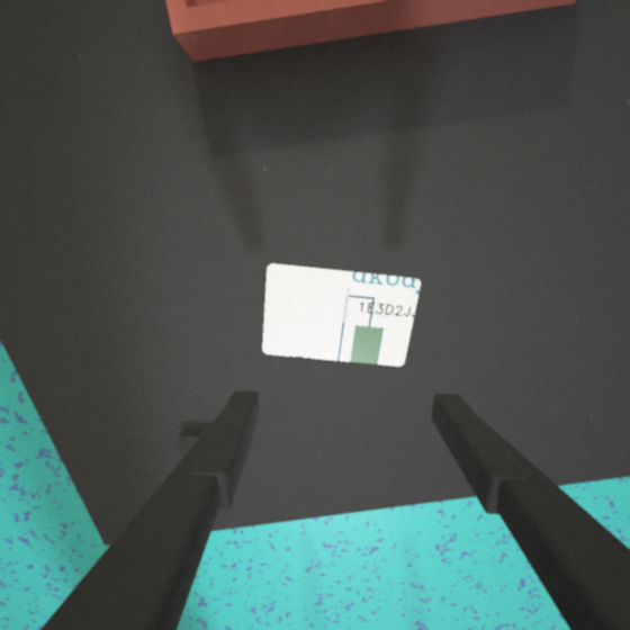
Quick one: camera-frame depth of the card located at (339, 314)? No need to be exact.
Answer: approximately 17 cm
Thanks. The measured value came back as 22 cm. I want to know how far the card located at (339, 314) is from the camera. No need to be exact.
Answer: 22 cm
